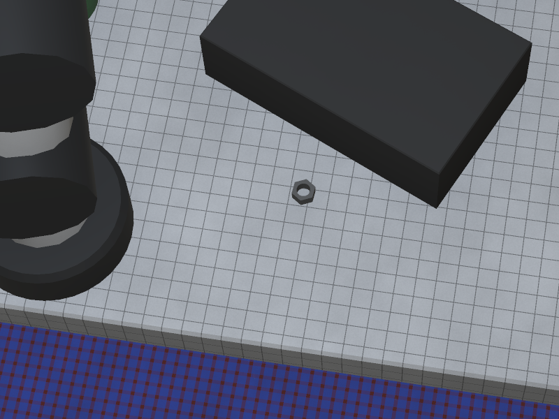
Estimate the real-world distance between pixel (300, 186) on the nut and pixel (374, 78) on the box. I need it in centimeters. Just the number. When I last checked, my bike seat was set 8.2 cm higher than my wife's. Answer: 8
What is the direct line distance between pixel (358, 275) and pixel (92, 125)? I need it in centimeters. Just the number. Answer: 19.3
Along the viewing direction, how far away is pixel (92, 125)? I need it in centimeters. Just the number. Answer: 115.3
